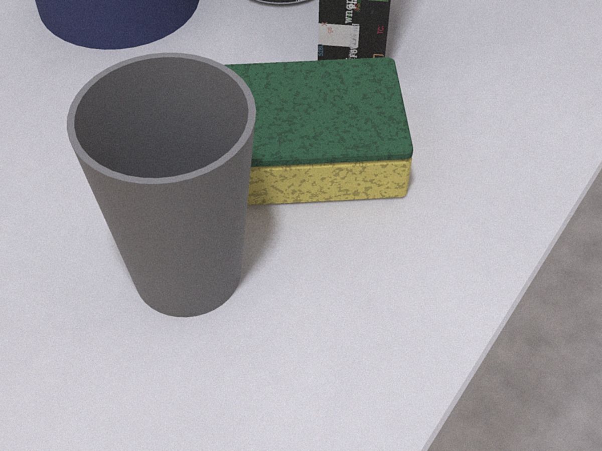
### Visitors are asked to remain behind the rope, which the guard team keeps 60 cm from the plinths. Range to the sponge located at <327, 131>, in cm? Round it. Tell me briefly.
Roughly 45 cm from the viewpoint.

